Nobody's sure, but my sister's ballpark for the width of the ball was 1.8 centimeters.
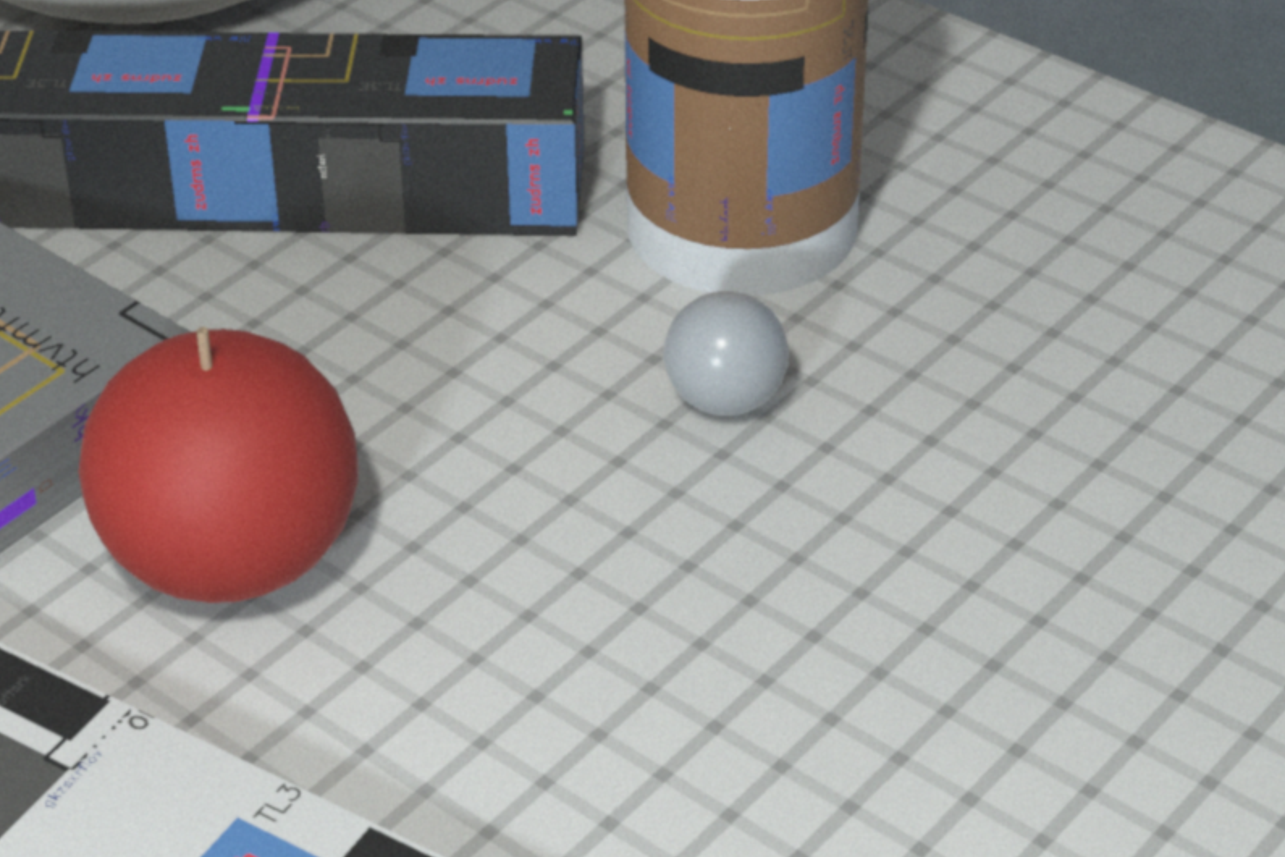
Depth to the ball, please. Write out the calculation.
Actual size ≈ 2.9 cm
Opposite edges: (665, 353), (787, 353)
Size in the image = 787 - 665 = 122 px
Focal length ≈ 2840 px
Depth = focal length × actual size / size in the image = 2840 × 2.9 / 122 = 67.5 cm
